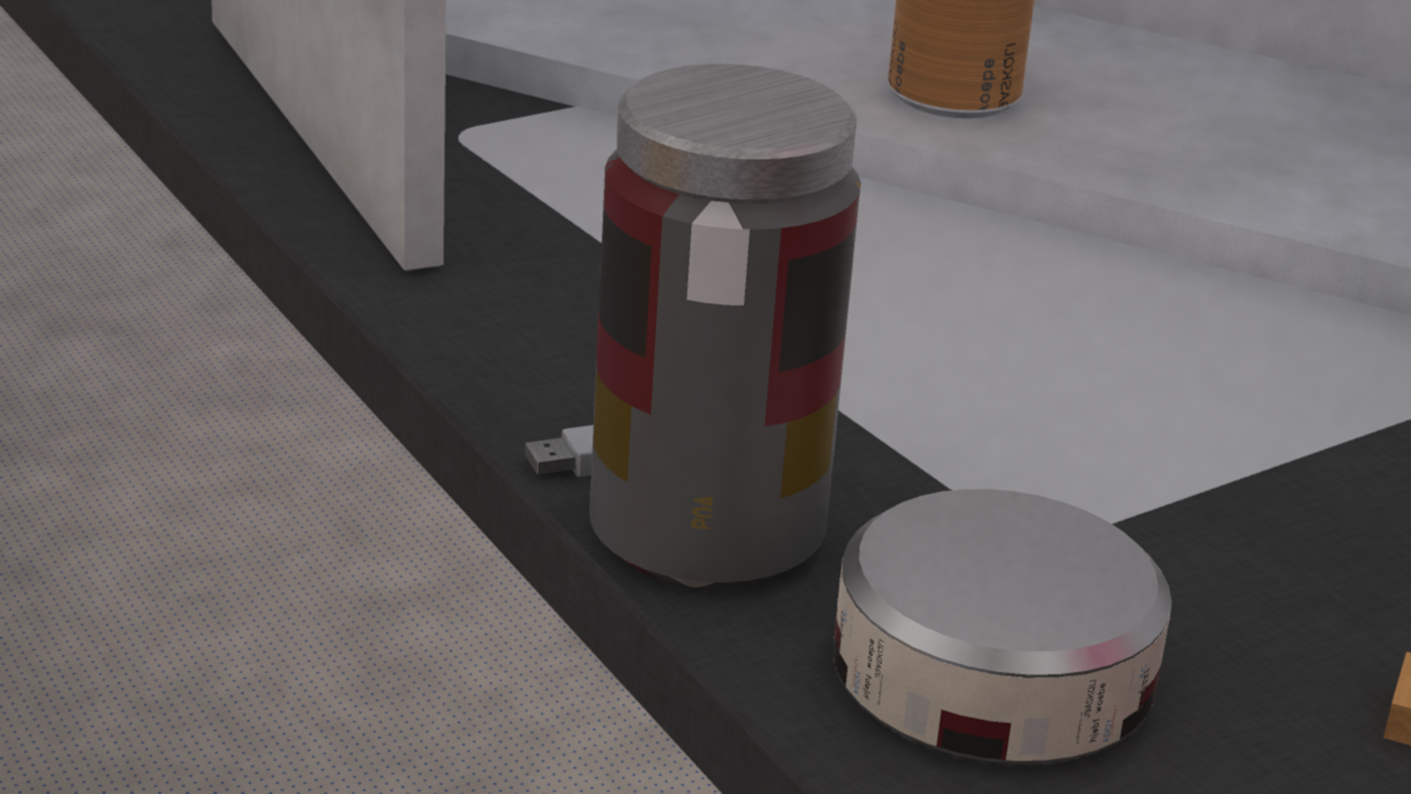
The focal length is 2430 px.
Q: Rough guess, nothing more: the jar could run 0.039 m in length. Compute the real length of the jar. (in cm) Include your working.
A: Depth ≈ 65.7 cm
Edge pixels: (708, 588), (739, 65)
Size in pixels = sqrt((739 - 708)^2 + (588 - 65)^2) = 524 px
Physical size = depth * size in pixels / focal length = 65.7 * 524 / 2430 = 14.2 cm
